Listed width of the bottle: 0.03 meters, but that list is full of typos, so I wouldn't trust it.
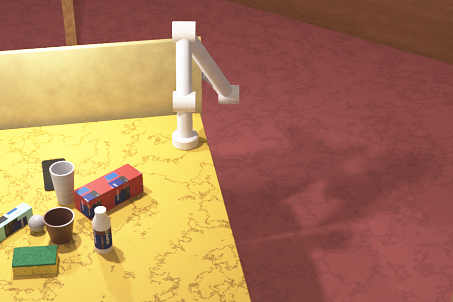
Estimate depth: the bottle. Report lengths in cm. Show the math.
Actual size ≈ 4.9 cm
Edge pixels: (93, 230), (111, 229)
Size in pixels = sqrt((111 - 93)^2 + (230 - 229)^2) = 18 px
Focal length ≈ 880 px
Depth = focal length * actual size / size in pixels = 880 * 4.9 / 18 = 239.6 cm
